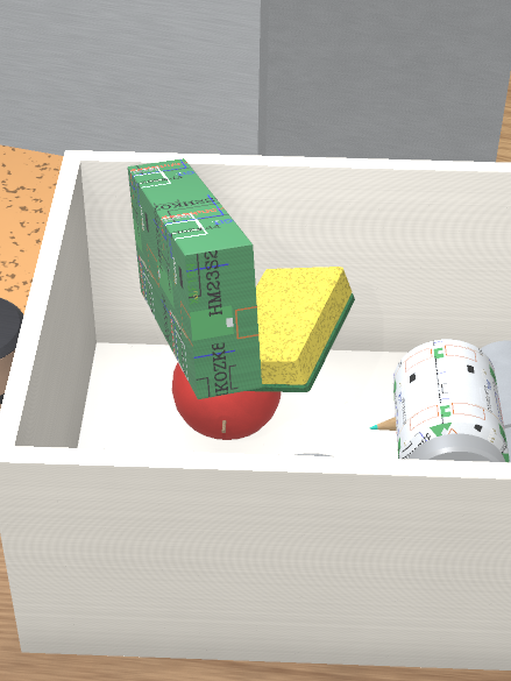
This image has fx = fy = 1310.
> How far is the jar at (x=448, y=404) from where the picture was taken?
76.3 centimeters
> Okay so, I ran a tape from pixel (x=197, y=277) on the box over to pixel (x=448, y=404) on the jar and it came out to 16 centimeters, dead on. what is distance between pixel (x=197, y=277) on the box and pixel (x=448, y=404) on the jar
16 centimeters
